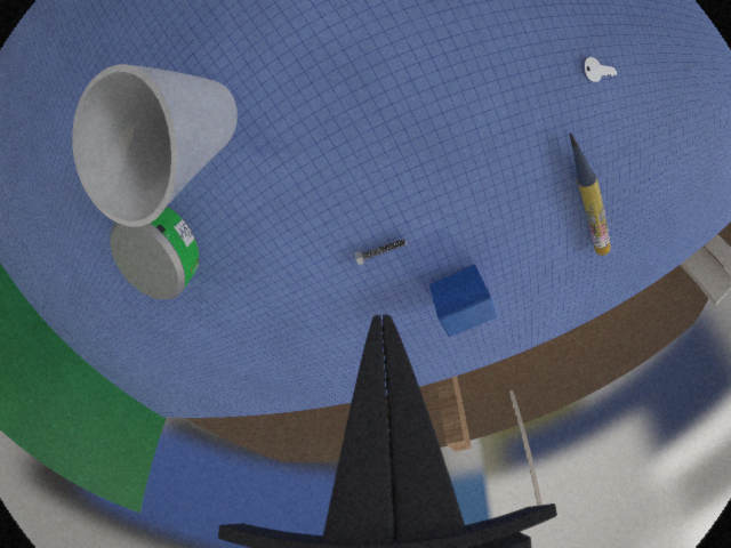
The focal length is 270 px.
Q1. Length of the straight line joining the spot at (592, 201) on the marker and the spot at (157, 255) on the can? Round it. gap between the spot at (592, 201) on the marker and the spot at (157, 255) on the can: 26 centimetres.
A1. 26 centimetres.

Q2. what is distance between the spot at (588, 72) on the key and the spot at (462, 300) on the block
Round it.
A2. 16 centimetres.

